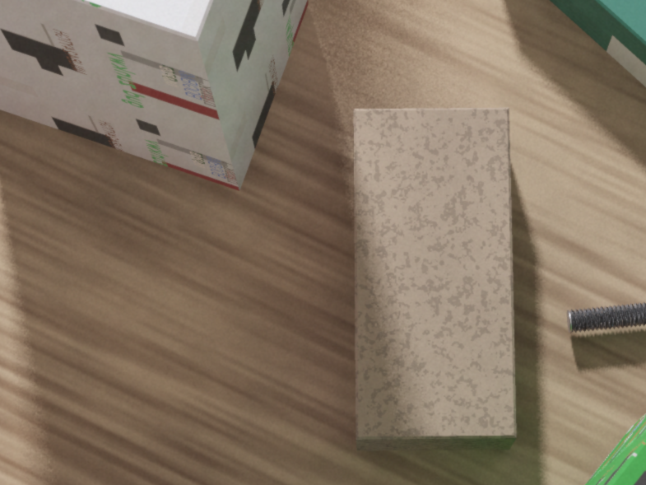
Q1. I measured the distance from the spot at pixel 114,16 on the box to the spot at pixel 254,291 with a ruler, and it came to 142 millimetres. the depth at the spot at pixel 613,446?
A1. roughly 556 millimetres

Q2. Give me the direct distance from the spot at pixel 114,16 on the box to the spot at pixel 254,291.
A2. 142 millimetres

